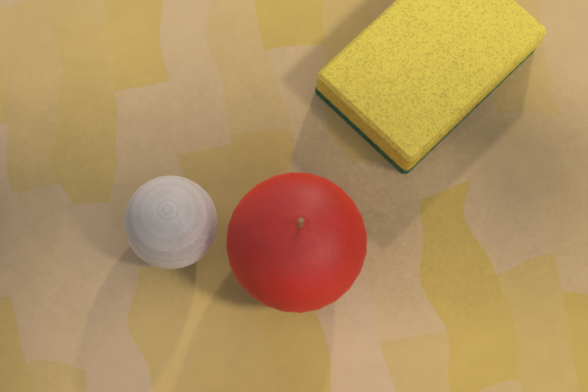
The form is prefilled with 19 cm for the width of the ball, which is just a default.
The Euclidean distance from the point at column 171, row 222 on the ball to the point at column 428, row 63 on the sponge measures 16.4 cm.
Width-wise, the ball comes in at 4.6 cm.
